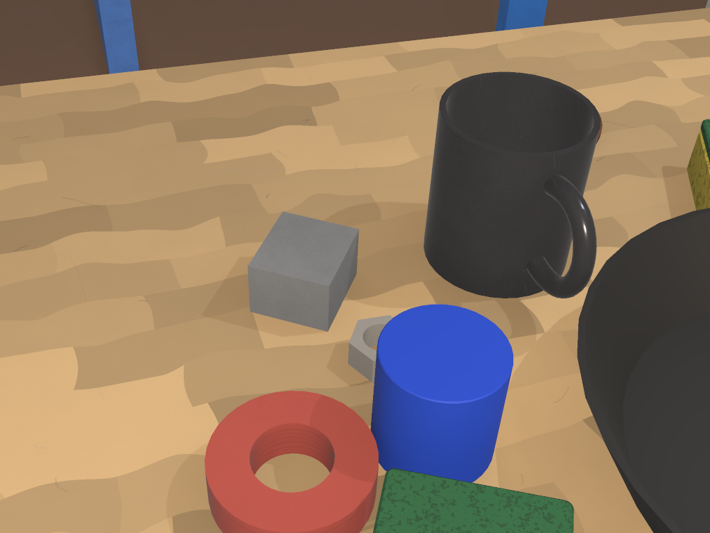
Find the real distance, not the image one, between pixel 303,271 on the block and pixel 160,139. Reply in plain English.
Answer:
Measured in 3D, the distance from pixel 303,271 on the block to pixel 160,139 is 0.17 m.
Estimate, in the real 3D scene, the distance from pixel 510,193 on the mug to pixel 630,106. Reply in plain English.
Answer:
The distance from pixel 510,193 on the mug to pixel 630,106 is 0.22 m.
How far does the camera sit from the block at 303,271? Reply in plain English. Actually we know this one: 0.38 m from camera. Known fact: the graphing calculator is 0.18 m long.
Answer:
The block at 303,271 is at a depth of 0.38 m.
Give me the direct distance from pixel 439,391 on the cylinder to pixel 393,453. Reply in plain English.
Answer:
As the crow flies, pixel 439,391 on the cylinder to pixel 393,453 is 0.04 m.
